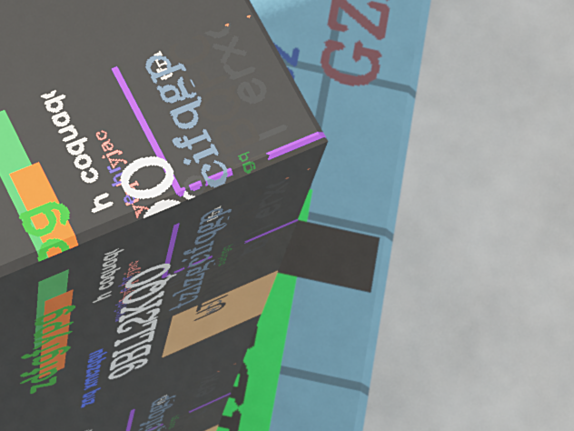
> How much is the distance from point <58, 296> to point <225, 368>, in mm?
63 mm
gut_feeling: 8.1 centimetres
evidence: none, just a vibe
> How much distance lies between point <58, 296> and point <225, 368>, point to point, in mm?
63 mm
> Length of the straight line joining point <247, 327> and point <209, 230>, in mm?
44 mm
